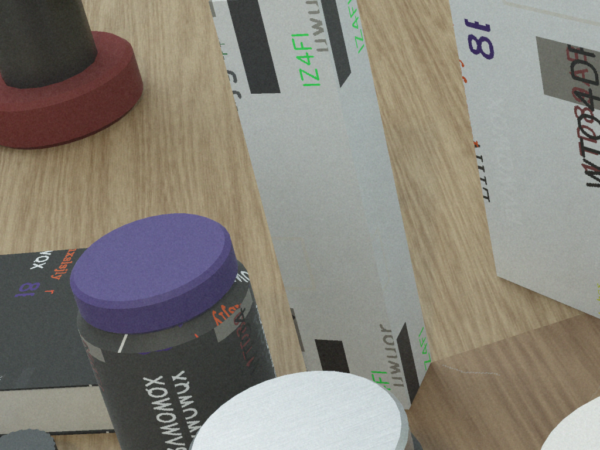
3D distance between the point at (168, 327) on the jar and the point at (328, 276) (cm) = 10.9
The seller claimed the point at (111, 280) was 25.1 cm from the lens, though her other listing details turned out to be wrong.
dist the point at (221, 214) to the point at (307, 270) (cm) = 21.8
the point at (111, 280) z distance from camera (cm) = 53.7
